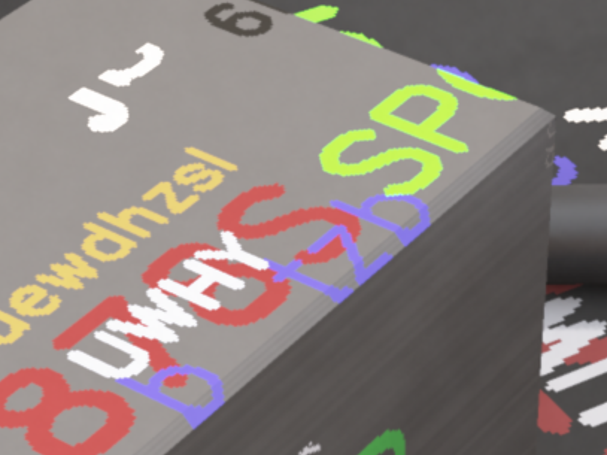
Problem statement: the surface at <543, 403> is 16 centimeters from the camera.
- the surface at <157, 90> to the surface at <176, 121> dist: 0.3 centimeters.
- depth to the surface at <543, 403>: 16 centimeters.
